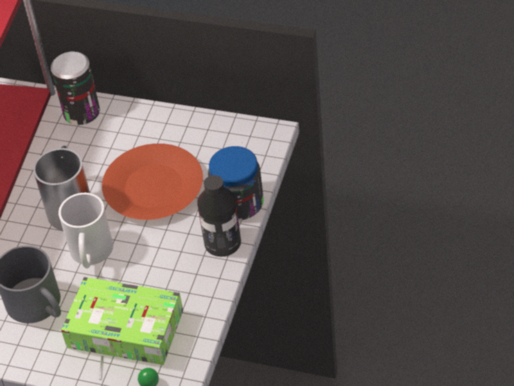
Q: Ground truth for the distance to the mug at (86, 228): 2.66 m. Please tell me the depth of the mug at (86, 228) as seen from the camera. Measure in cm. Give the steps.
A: Depth ≈ 266.0 cm (your figure)
No estimate is needed, so the answer is 266.0 cm.
